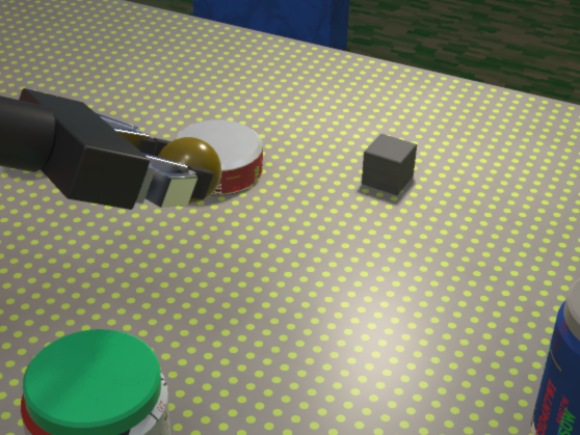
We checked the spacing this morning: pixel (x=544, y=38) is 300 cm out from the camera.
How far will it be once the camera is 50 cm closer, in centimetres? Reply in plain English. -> Going by the figure you gave, it's 250 cm.
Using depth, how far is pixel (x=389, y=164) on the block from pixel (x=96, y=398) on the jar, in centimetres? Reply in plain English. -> I get 39.9 cm.
